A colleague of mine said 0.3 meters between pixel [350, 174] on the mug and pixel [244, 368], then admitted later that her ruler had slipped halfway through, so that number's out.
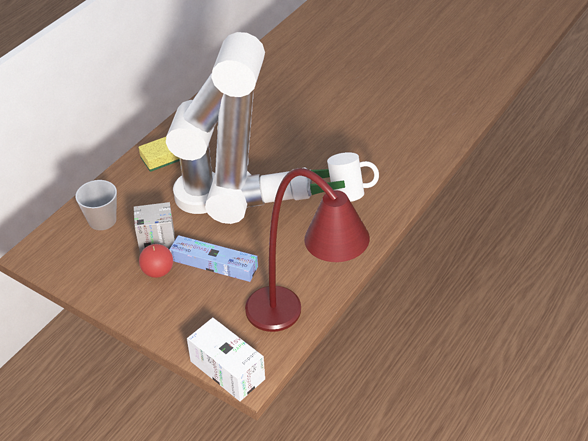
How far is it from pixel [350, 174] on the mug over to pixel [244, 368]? roughly 0.49 meters
